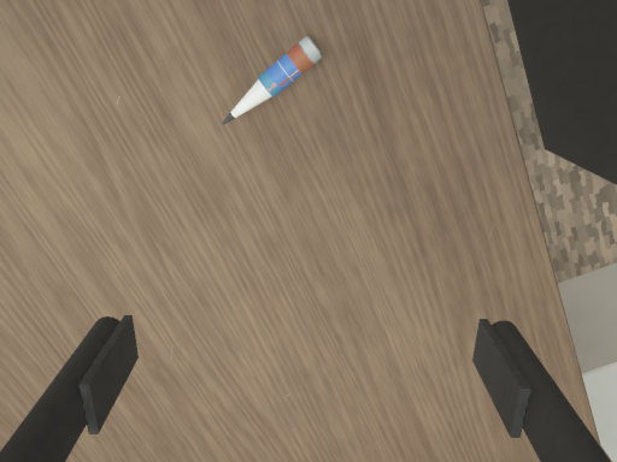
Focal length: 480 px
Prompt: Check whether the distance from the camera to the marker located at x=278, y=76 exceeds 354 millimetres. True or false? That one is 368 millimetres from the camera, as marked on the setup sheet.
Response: True.

